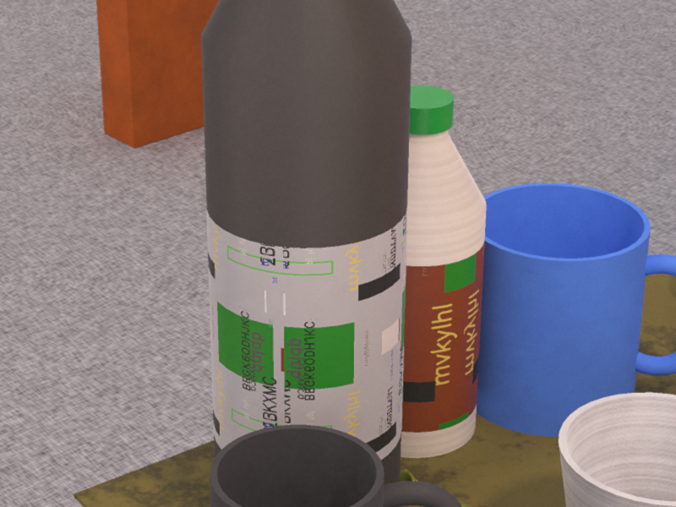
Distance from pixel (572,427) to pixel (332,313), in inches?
4.5 in.
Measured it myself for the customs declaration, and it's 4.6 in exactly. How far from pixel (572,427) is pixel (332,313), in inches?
4.6 in.
